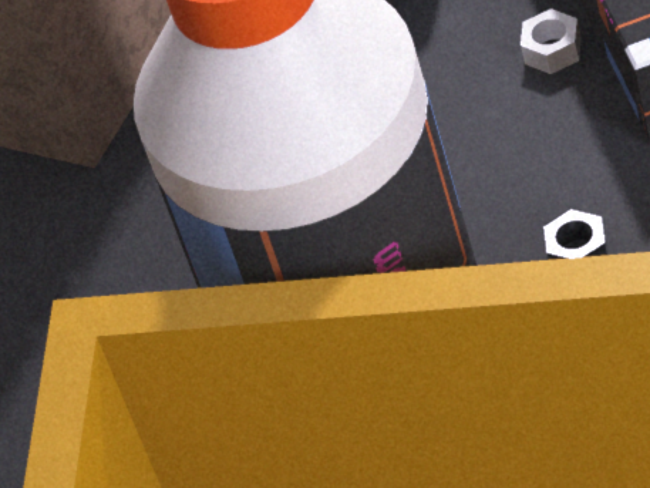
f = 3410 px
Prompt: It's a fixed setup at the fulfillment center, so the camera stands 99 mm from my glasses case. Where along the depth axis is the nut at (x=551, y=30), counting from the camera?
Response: 805 mm

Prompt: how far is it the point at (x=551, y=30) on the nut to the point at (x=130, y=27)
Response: 100 mm

